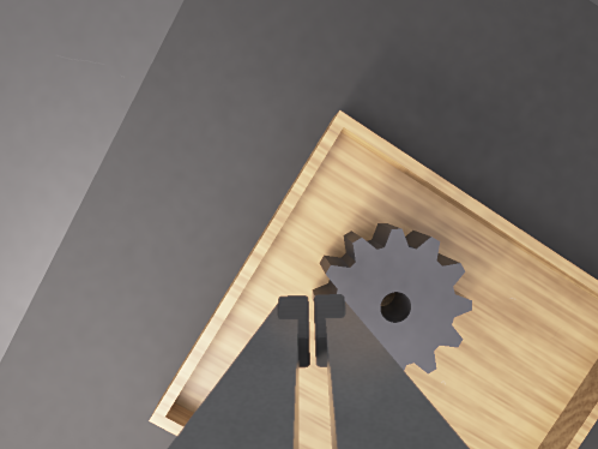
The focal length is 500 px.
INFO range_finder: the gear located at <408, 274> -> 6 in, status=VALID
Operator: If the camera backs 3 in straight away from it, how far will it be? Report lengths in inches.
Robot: 9 in
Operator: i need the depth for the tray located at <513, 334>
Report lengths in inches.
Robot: 7 in
